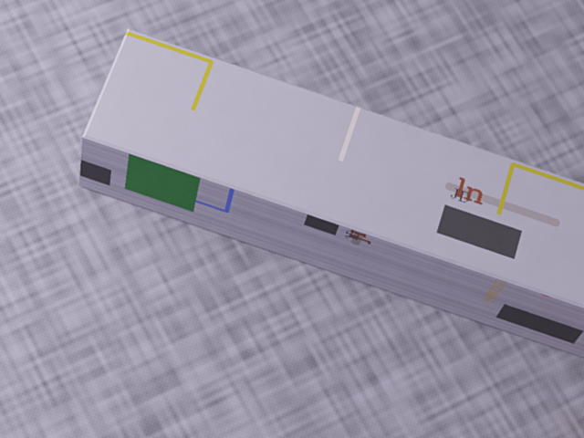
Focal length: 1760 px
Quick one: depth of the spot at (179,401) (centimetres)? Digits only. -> 58.3
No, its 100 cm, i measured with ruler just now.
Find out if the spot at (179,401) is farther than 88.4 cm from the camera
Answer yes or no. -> yes
